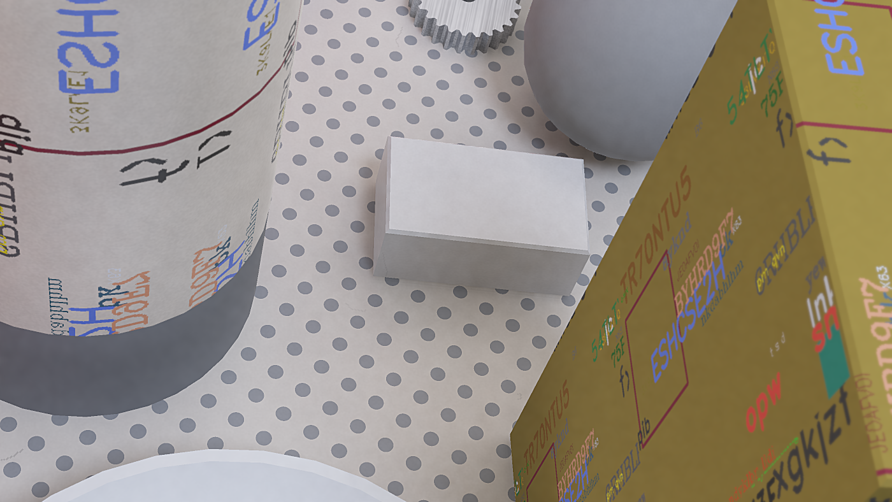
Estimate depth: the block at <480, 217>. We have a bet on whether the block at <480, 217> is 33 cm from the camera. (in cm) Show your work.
Actual size ≈ 3.8 cm
Endpoints: (475, 286), (490, 148)
Size in pixels = √((490 - 475)² + (286 - 148)²) = 139 px
Focal length ≈ 1430 px
Distance from the camera = focal length · actual size / size in pixels = 1430 · 3.8 / 139 = 39.1 cm
